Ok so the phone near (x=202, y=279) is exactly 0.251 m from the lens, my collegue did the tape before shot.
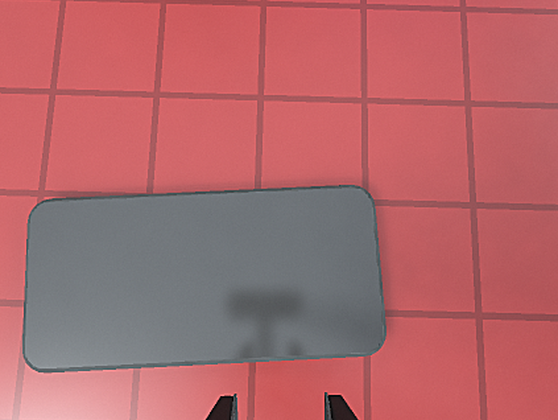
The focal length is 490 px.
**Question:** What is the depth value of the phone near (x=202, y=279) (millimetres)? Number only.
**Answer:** 251

